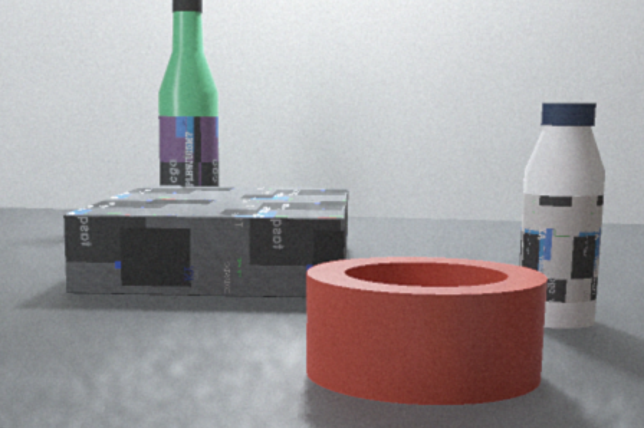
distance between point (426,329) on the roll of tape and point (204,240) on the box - 28.3 cm
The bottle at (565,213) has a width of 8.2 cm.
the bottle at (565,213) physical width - 8.2 cm
